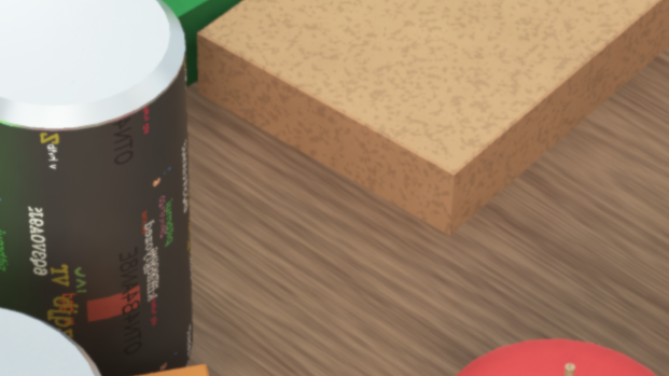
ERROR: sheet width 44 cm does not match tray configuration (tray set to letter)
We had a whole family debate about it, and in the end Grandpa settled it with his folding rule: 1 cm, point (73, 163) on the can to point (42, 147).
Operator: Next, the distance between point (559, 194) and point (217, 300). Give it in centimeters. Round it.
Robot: 12 cm
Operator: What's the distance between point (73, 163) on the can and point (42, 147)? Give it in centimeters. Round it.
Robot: 1 cm
